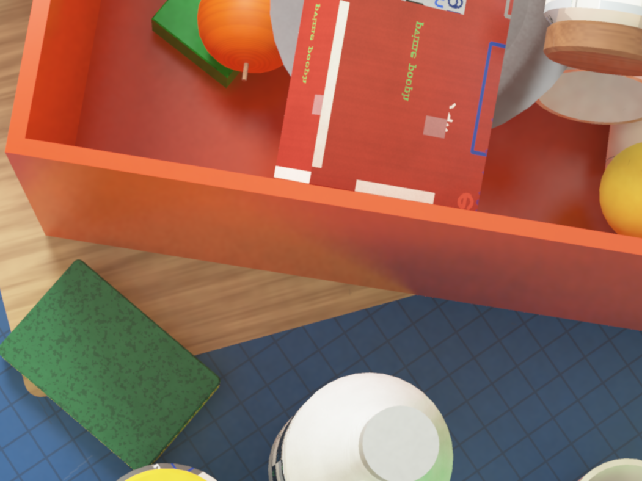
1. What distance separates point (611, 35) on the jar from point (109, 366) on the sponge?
0.328 m
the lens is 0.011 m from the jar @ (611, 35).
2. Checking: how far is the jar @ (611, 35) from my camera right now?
That 0.011 m doesn't fit this picture. I'd estimate 0.807 m.
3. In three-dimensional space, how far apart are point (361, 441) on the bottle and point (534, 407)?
0.323 m
